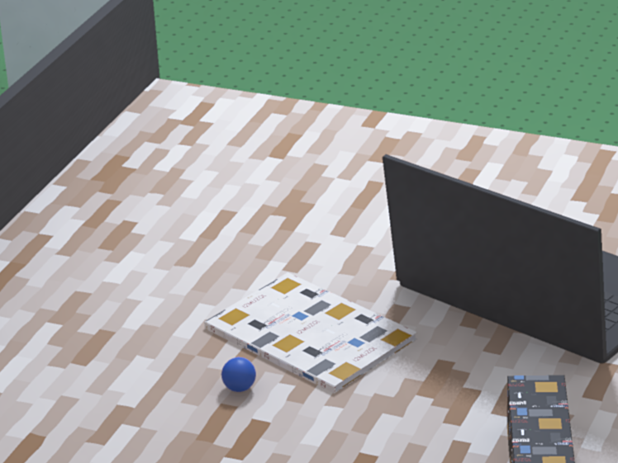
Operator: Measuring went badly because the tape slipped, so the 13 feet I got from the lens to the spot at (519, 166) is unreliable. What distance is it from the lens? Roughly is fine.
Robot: about 10 feet
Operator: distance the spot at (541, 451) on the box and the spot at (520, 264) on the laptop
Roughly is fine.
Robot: about 1 foot
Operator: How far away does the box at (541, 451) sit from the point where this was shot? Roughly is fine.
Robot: about 7 feet
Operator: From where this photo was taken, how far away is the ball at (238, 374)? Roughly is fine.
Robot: about 8 feet
